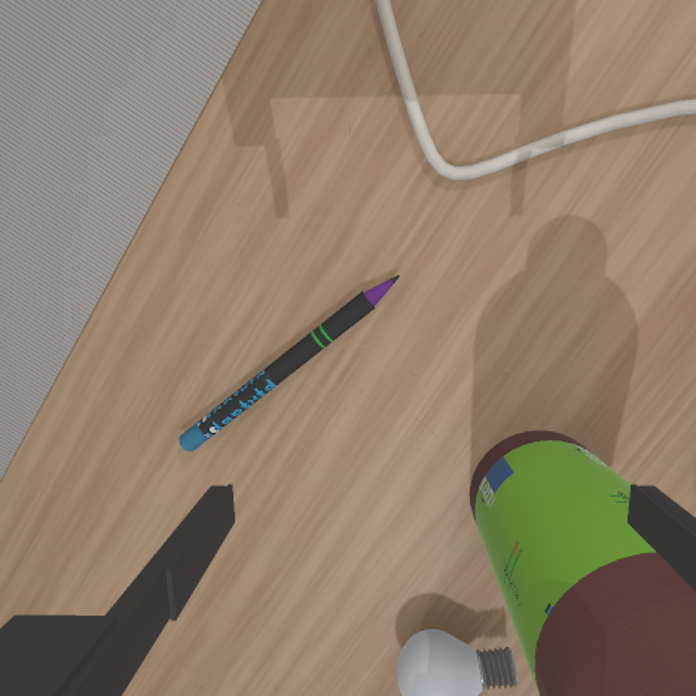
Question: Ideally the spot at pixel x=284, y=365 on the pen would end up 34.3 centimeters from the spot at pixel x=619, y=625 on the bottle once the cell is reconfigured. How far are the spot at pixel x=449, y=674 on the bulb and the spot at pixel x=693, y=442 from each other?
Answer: Somewhere around 16.1 centimeters.

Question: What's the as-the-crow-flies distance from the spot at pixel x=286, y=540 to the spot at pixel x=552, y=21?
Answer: The distance is about 27.2 centimeters.

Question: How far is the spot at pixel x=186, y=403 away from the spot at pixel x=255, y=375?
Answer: Somewhere around 3.8 centimeters.

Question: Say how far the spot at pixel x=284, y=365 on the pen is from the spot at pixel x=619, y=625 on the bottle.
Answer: I'd say 15.5 centimeters.

